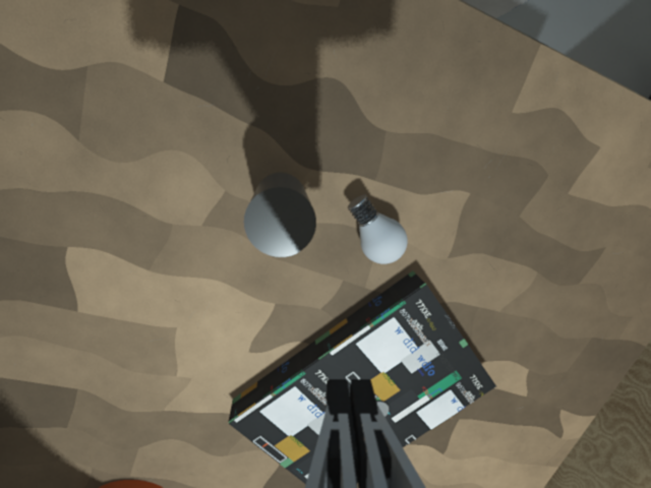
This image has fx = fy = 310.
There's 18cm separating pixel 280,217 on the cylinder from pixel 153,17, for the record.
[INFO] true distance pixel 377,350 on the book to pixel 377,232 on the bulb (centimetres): 12.6
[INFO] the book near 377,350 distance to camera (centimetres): 31.1
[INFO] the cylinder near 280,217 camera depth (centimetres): 19.6
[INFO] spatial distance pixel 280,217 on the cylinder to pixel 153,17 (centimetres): 18
